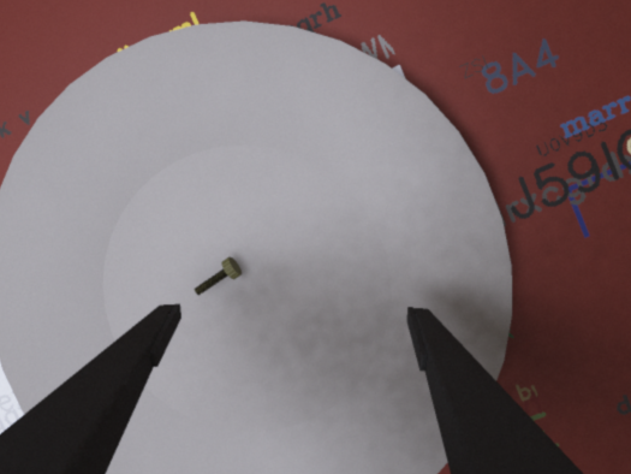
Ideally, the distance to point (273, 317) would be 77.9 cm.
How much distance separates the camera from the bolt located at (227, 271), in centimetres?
21.9 cm
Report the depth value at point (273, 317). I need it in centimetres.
23 cm
